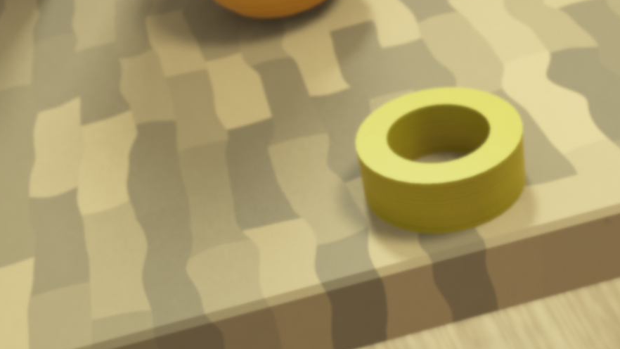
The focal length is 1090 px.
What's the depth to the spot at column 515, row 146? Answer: About 32.3 cm.
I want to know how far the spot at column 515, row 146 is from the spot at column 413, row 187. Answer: About 3.3 cm.
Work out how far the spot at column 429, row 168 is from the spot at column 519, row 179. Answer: About 3 cm.
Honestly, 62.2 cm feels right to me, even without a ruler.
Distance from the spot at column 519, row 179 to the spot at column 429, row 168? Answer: About 3 cm.
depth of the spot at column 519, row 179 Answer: About 33 cm.
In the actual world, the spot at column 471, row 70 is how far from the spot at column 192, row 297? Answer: About 14 cm.
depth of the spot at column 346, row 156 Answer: About 36.7 cm.
